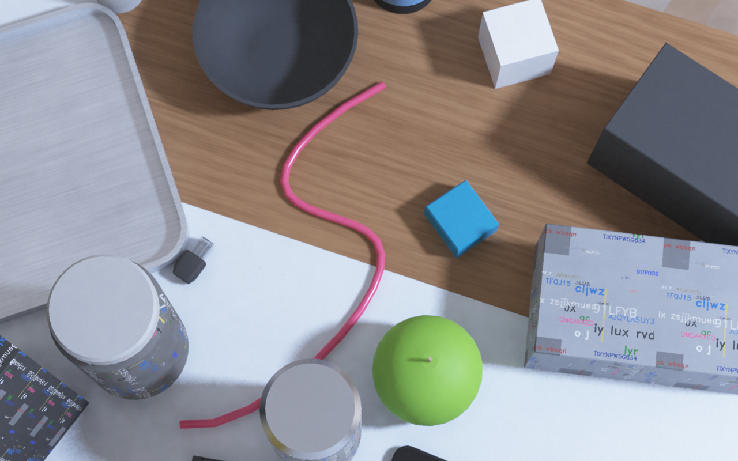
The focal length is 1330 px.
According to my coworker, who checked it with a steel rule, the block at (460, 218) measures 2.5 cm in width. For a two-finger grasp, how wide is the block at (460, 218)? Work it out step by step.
Real size ≈ 2.5 cm (from the question)
So the width is 2.5 cm.
